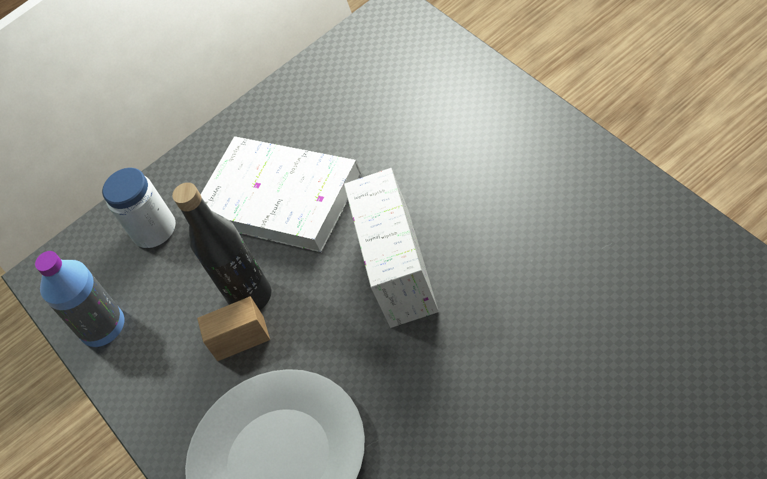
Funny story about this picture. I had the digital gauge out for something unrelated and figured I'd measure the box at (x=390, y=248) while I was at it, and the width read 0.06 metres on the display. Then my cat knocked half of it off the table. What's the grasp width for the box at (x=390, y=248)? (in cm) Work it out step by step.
Physical size ≈ 6.0 cm (as stated)
So the width is 6.0 cm.
